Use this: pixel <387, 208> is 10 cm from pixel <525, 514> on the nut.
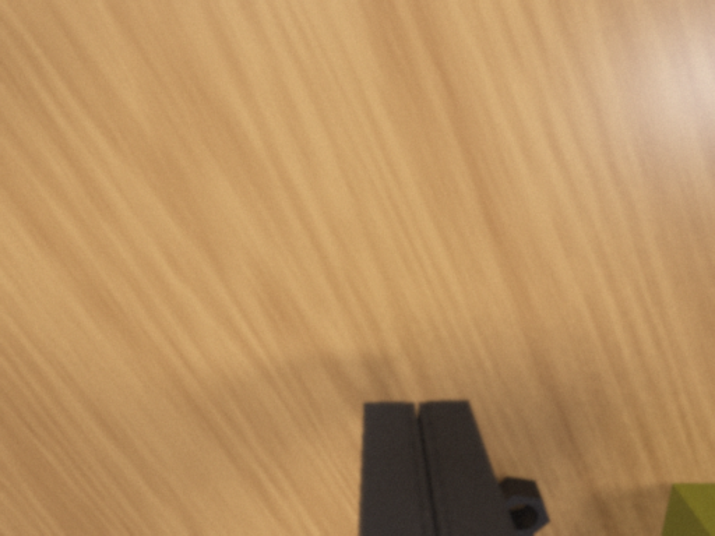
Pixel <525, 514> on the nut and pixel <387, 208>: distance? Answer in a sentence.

The Euclidean distance from pixel <525, 514> on the nut to pixel <387, 208> measures 10 cm.

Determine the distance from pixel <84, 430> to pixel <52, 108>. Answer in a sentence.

The 3D distance between pixel <84, 430> and pixel <52, 108> comes to 9 cm.

